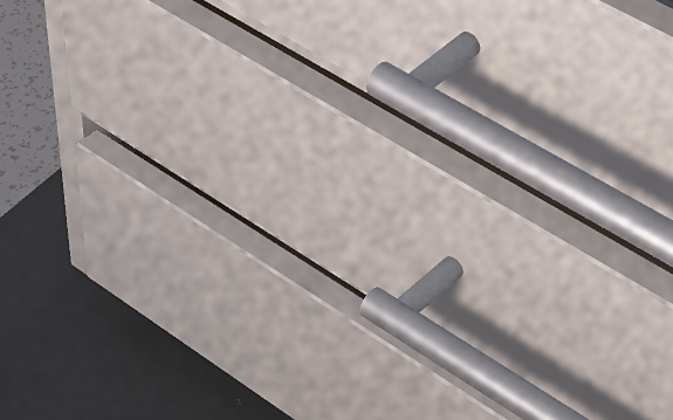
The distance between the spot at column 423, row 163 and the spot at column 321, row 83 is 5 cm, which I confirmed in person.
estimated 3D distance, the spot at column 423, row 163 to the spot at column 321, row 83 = 5 cm
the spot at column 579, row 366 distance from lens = 68.2 cm
